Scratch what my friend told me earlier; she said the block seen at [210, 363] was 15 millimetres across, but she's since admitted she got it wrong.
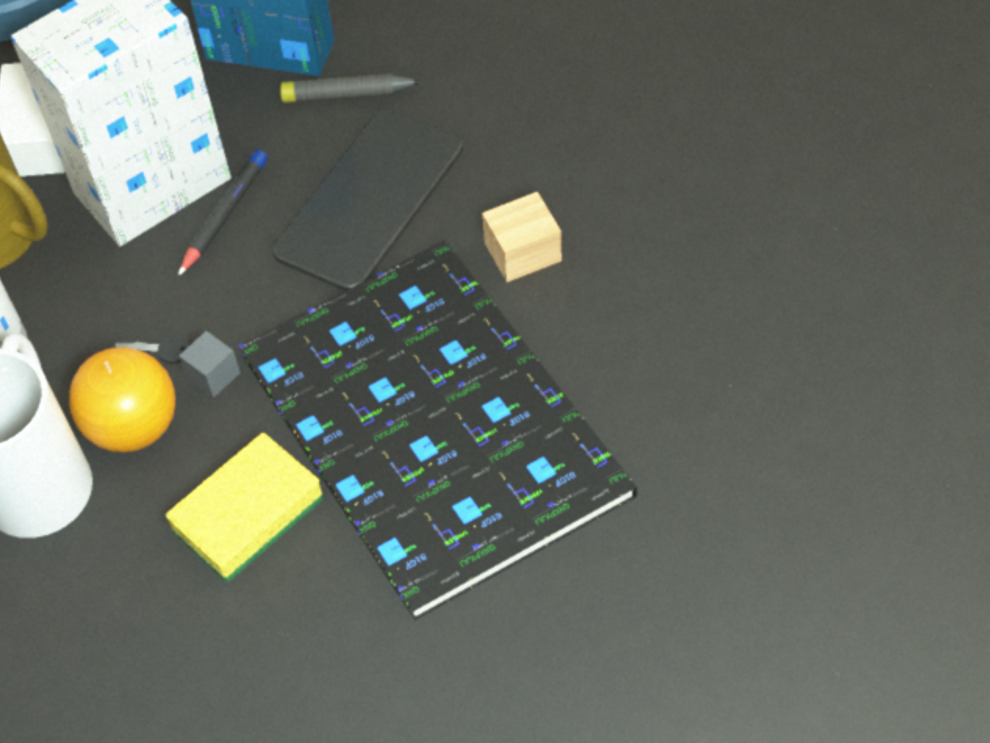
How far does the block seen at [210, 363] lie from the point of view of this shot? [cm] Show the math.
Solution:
True span: about 3.5 cm
Edge pixels: (191, 381), (228, 347)
Span in the image = sqrt((228 - 191)^2 + (381 - 347)^2) = 50 px
Focal length: about 1600 px
Distance from the camera = focal length * true span / span in the image = 1600 * 3.5 / 50 = 112.0 cm
